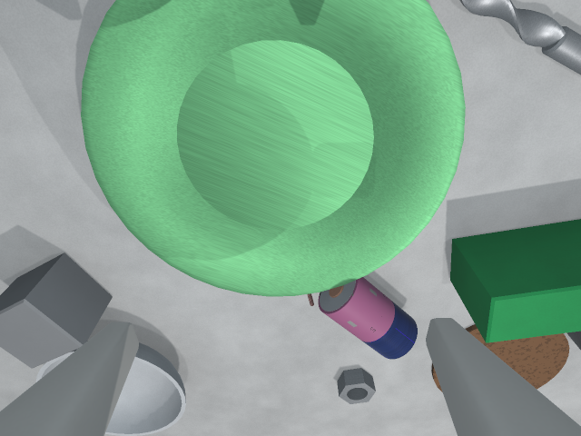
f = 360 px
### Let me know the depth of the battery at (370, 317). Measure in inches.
8.6 inches.

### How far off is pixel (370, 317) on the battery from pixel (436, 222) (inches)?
2.7 inches.

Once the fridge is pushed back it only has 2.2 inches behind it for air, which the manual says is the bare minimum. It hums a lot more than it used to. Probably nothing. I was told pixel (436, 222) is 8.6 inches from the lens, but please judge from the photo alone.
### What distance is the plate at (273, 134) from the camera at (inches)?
7.3 inches.

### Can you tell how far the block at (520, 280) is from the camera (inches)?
7.3 inches.

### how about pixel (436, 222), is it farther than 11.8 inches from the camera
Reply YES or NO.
NO.

